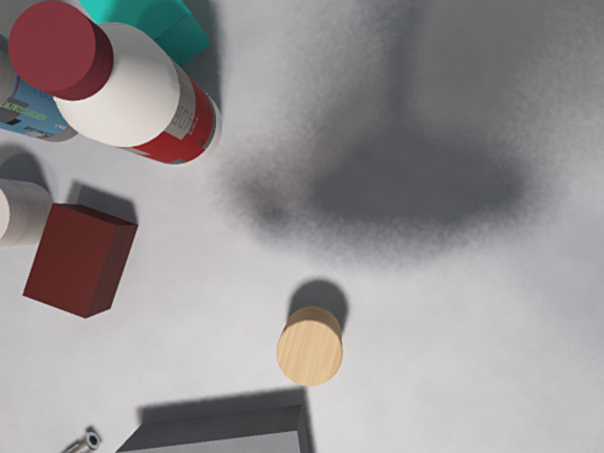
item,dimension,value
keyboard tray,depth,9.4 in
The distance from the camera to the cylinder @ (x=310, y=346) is 9.7 in.
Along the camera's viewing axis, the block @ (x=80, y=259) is 10.4 in out.
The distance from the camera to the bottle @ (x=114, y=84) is 6.9 in.
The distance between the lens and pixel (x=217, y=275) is 11.4 in.
